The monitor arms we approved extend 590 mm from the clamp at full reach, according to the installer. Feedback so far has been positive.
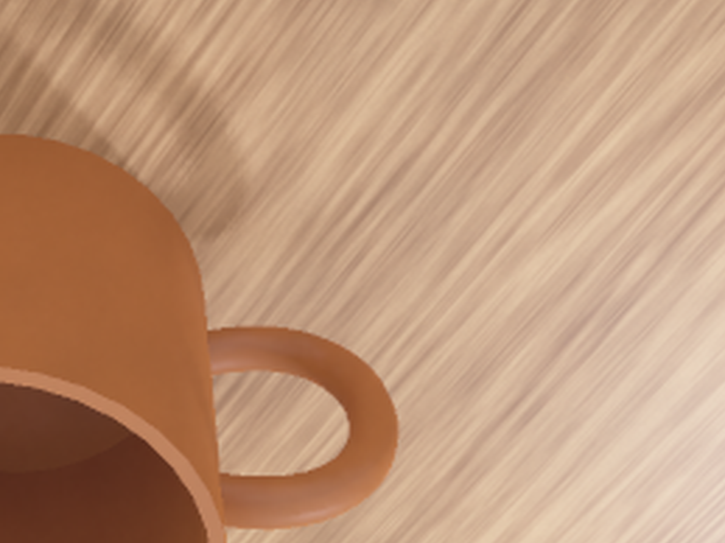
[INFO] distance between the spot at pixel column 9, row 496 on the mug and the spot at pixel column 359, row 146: 117 mm
